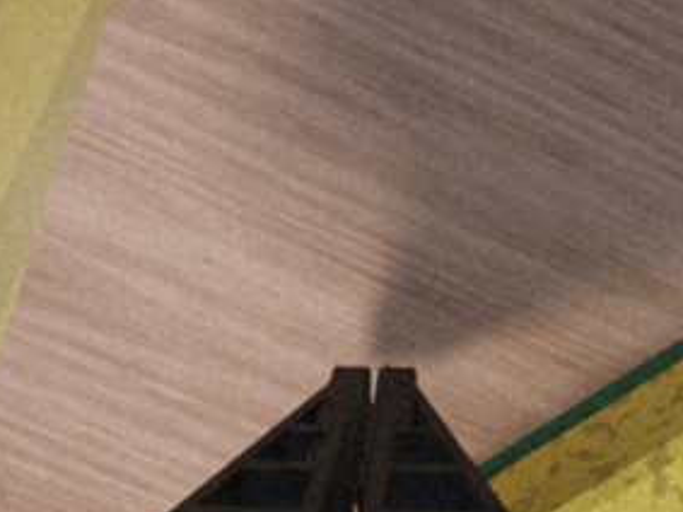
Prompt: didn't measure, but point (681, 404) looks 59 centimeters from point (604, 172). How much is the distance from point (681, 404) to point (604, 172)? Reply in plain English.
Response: In the real scene, point (681, 404) and point (604, 172) are separated by 4 centimeters, point to point.

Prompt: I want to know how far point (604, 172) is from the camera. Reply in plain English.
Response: The z-distance from the camera to point (604, 172) is 15.3 centimeters.

